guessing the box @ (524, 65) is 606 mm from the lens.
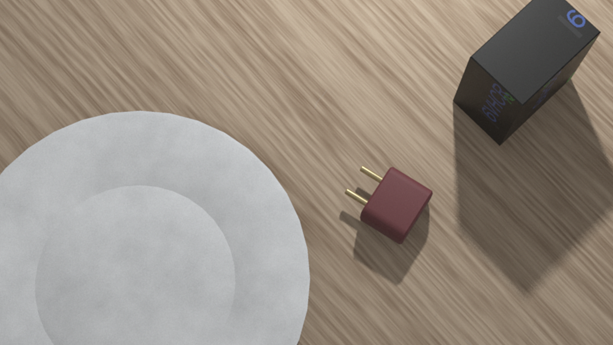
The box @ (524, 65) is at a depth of 722 mm.
